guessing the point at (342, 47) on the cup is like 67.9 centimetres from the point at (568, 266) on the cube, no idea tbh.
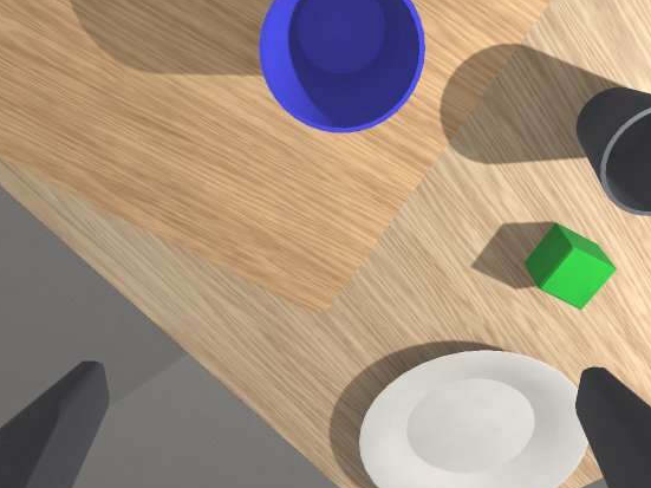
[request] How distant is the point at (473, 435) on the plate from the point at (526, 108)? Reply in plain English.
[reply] The Euclidean distance from the point at (473, 435) on the plate to the point at (526, 108) measures 30.2 centimetres.
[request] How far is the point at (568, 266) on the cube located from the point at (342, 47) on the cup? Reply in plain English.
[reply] A string stretched from the point at (568, 266) on the cube to the point at (342, 47) on the cup would measure 21.9 centimetres.
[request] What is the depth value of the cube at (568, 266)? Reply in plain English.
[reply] The cube at (568, 266) is at a depth of 44.1 centimetres.
